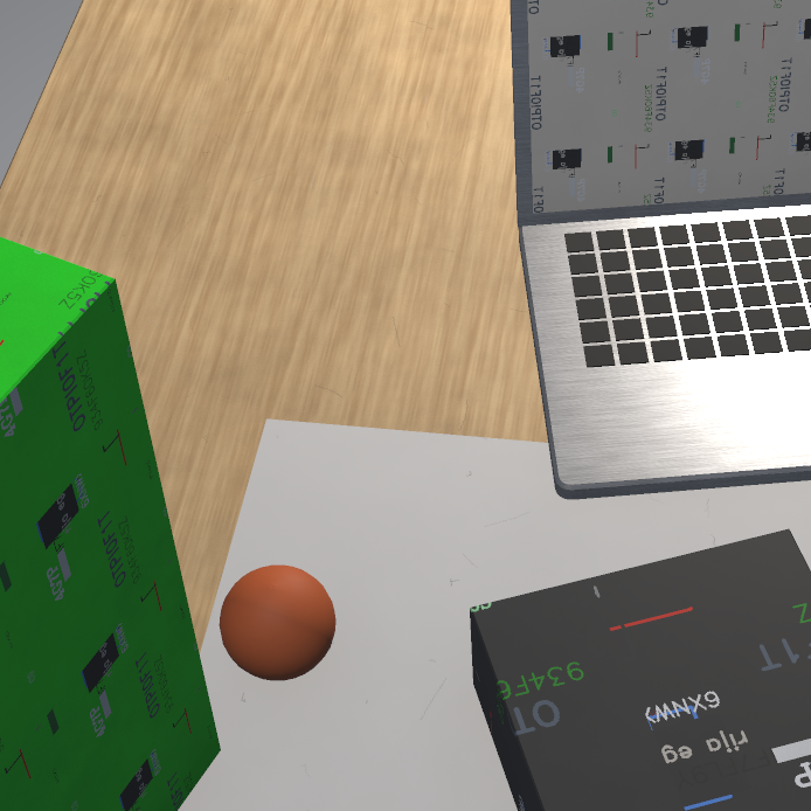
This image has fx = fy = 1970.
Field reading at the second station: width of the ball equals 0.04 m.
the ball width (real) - 0.04 m
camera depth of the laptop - 0.85 m
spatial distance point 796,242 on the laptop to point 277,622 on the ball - 0.3 m
